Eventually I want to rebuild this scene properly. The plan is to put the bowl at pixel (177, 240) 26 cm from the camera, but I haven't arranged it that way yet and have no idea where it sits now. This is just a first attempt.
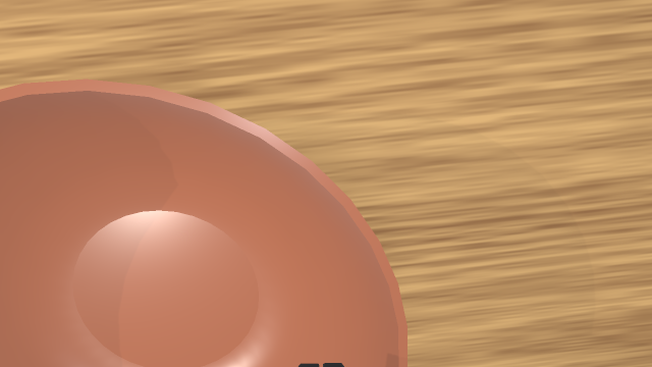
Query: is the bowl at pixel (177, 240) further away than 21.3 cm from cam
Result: Nope
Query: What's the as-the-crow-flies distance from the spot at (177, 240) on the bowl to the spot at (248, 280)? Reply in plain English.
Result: I'd say 3.4 cm.
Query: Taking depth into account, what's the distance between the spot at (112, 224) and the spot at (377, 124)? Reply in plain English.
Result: Just about 11.3 cm.
